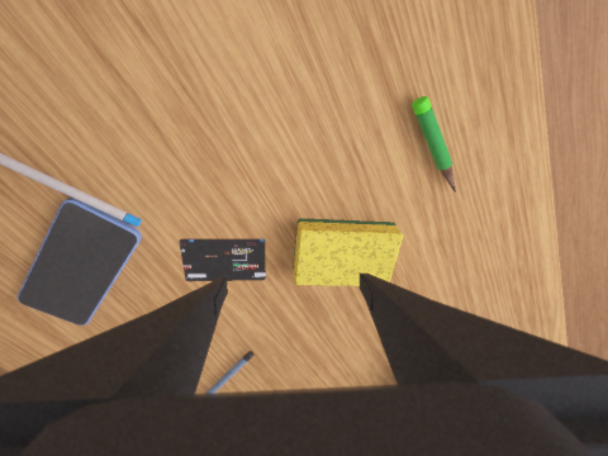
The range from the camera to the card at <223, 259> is 34 centimetres.
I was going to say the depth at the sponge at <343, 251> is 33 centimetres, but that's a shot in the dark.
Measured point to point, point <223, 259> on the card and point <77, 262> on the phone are 14 centimetres apart.
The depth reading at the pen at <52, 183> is 27 centimetres.
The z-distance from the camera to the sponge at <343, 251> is 32 centimetres.
